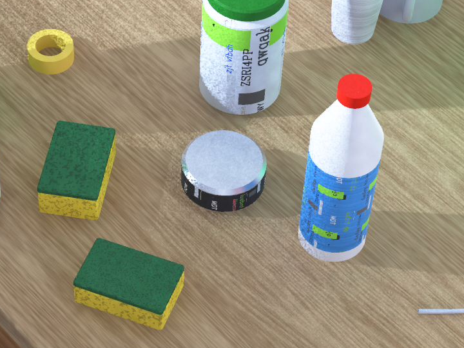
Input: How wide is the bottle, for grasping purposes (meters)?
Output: 0.07 m
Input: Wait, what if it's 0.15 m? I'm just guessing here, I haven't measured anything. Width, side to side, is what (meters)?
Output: 0.07 m
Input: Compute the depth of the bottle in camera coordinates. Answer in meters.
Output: 1.37 m
